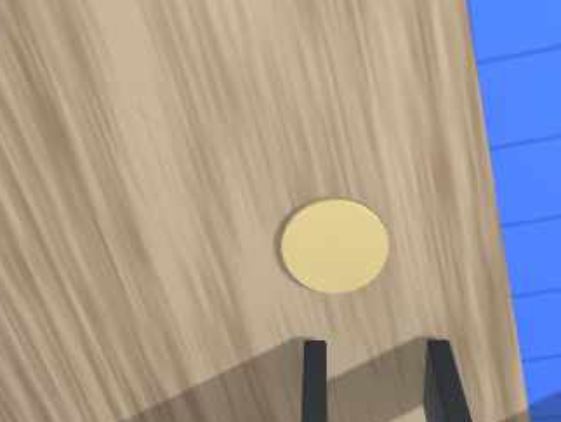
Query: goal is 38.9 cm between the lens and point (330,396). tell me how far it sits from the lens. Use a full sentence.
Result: Relative to the camera, point (330,396) sits at a depth of 13.6 cm.
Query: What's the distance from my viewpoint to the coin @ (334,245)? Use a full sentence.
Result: The depth of the coin @ (334,245) is 11.7 cm.
